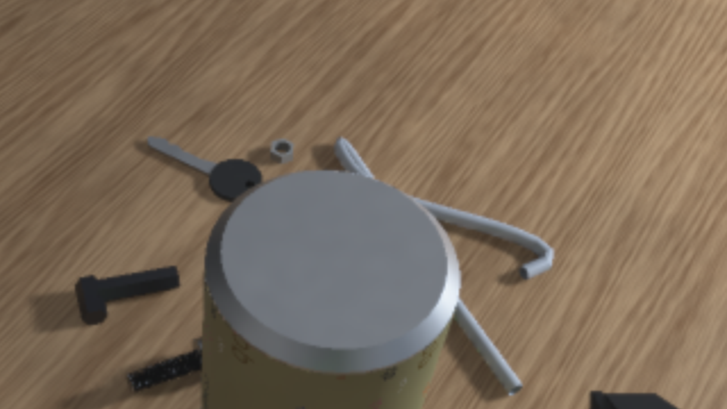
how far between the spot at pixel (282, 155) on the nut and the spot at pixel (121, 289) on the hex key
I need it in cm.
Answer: 9.7 centimeters
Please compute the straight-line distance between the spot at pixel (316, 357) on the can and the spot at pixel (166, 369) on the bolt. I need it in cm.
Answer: 13.4 centimeters
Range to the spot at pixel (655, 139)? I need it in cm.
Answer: 49.7 centimeters
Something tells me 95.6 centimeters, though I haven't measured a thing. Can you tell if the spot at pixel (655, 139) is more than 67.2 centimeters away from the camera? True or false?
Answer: false
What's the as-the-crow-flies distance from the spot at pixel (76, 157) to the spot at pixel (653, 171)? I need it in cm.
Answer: 25.3 centimeters
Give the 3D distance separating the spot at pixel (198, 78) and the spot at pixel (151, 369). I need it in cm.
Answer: 16.4 centimeters
